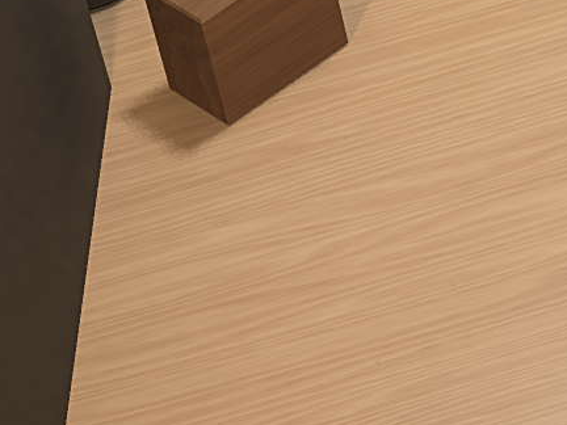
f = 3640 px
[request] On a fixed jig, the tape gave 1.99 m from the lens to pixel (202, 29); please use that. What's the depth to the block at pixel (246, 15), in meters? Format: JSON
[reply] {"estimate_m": 2.01}
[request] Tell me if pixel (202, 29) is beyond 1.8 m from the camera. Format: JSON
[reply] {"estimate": true}
